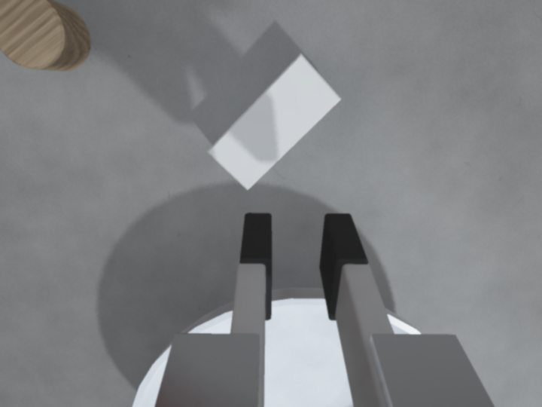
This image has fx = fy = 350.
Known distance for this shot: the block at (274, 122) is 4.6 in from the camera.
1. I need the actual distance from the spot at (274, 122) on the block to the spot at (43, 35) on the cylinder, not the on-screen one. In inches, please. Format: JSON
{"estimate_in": 2.9}
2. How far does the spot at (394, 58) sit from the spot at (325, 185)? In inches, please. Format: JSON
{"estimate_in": 2}
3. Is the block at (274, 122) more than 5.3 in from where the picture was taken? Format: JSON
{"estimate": false}
